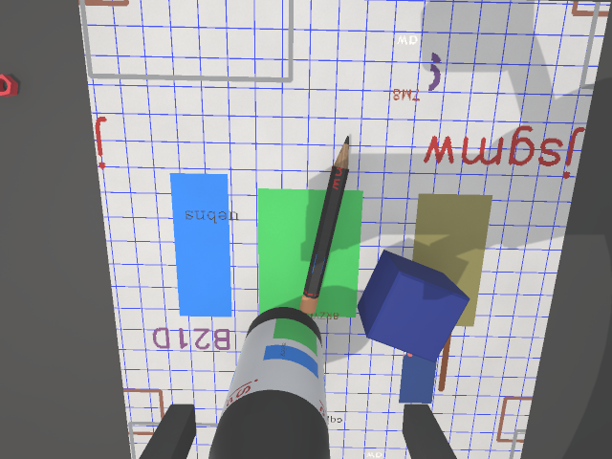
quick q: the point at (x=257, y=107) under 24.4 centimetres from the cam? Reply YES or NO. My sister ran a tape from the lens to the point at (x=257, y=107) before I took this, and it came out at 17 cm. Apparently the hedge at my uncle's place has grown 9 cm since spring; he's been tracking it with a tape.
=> YES.
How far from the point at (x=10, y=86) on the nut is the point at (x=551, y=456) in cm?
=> 35.8 centimetres.
